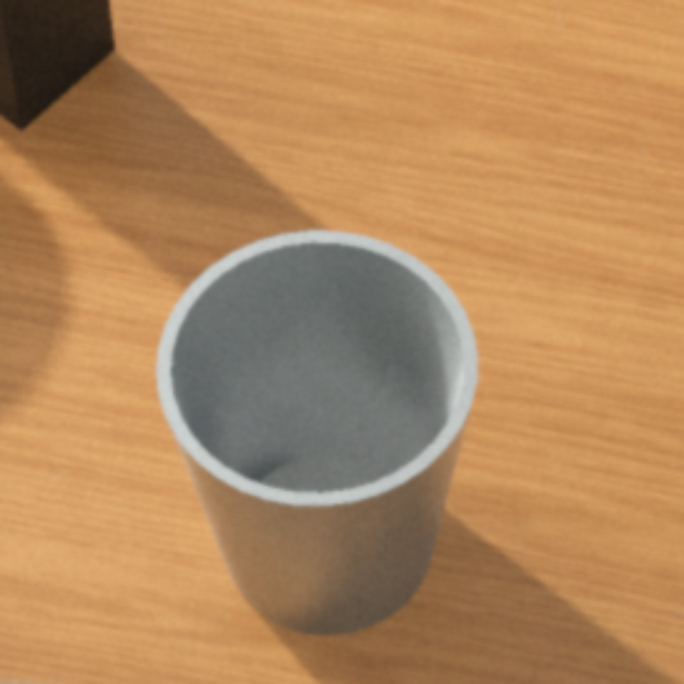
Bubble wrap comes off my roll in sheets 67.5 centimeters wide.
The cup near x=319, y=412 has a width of 6.5 centimeters.
